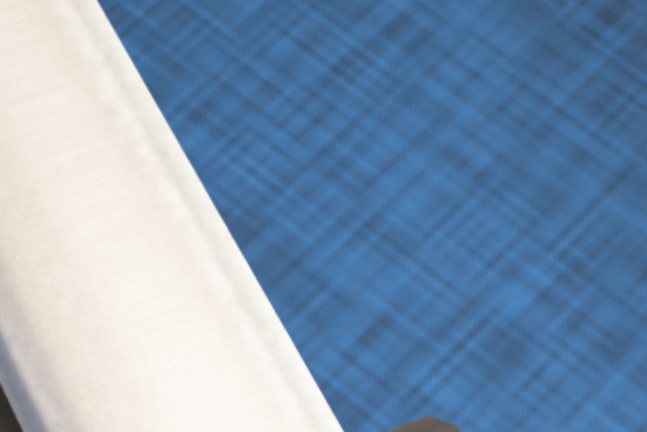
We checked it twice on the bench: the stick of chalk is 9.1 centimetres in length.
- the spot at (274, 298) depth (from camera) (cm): 107.2
